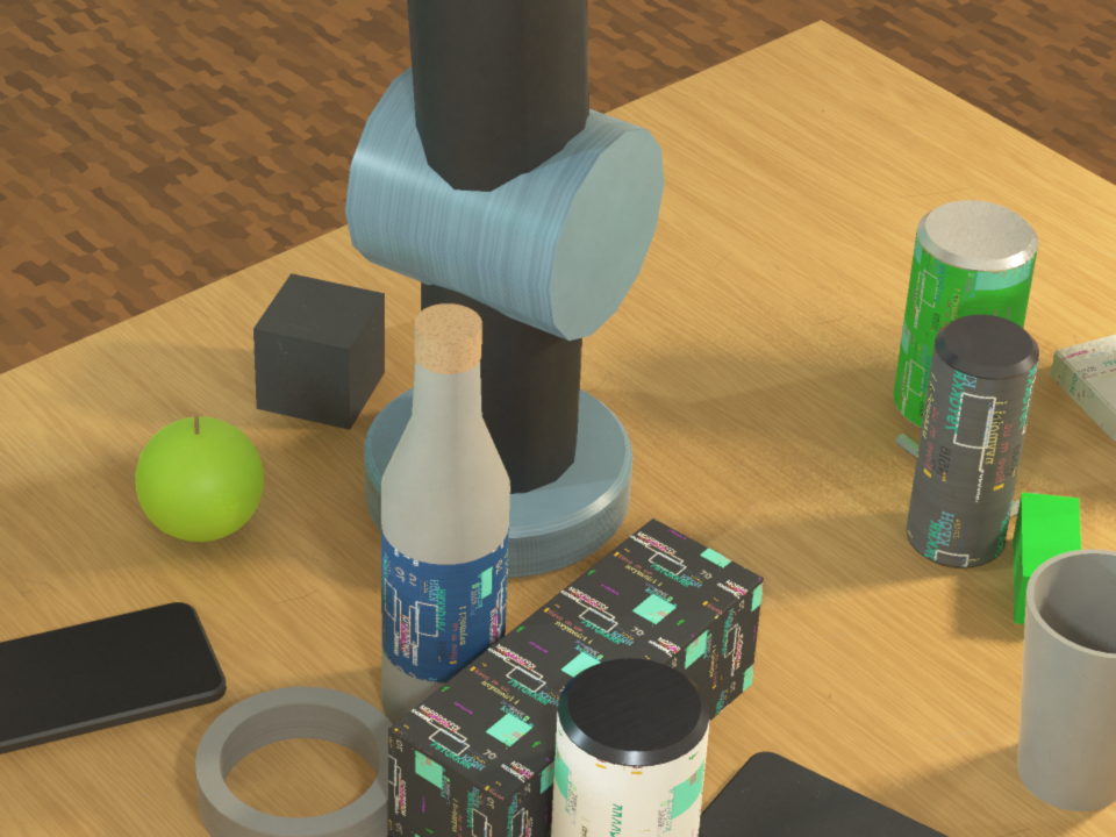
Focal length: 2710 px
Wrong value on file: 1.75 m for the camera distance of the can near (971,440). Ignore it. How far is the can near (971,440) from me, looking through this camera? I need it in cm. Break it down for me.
Physical size ≈ 5.2 cm
Opposite edges: (920, 433), (1021, 449)
Apparent size = √((1021 − 920)² + (449 − 433)²) = 102 px
Depth = focal length × physical size / apparent size = 2710 × 5.2 / 102 = 138.2 cm
